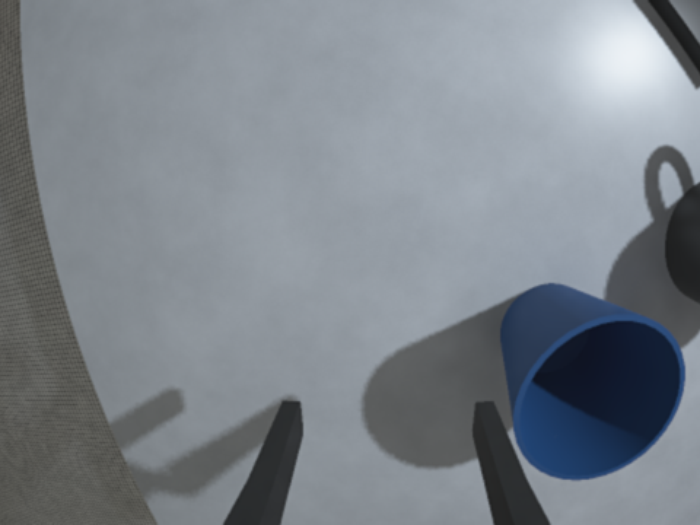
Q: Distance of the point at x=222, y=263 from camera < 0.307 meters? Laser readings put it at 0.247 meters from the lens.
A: yes
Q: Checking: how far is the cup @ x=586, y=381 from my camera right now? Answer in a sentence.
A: That's 0.218 meters.
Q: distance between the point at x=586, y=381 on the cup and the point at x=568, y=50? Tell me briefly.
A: Straight line: 0.174 meters.
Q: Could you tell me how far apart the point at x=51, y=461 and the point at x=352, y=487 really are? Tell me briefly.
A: 1.621 meters
